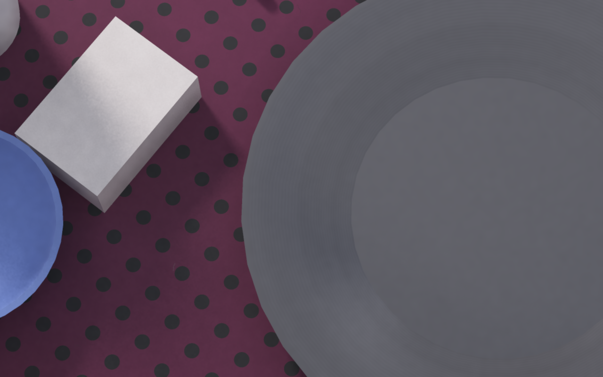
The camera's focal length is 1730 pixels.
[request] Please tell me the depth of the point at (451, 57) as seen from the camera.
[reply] 77.1 cm.
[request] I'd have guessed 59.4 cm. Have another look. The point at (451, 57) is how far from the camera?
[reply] 77.1 cm.
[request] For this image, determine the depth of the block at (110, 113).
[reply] 74.6 cm.
